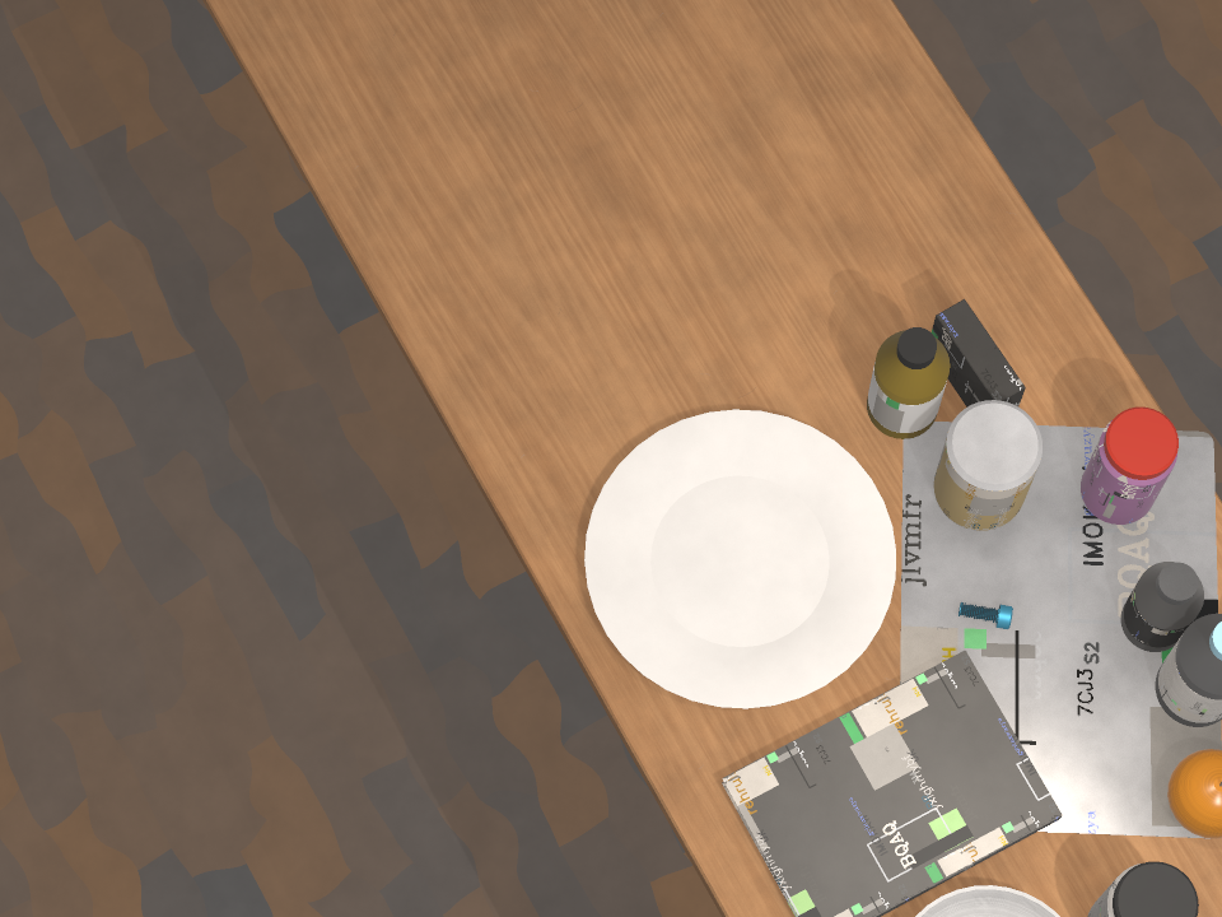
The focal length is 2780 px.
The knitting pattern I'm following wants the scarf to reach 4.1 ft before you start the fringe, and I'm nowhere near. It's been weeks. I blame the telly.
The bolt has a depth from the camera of 7.2 ft.
